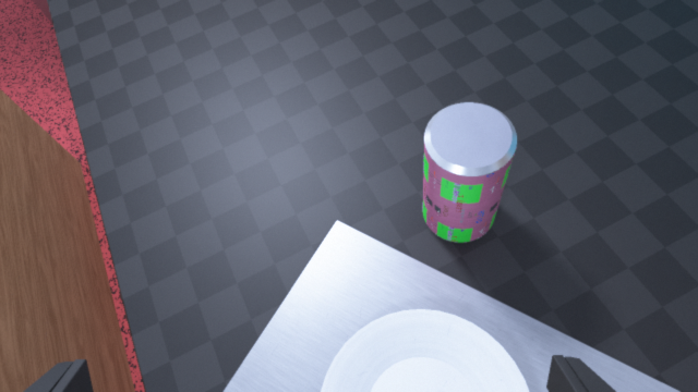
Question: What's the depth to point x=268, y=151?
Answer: It's 520 mm away.

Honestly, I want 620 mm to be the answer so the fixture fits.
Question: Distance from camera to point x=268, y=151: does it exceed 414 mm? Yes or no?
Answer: Yes

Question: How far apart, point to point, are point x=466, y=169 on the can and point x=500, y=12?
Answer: Just about 328 mm.

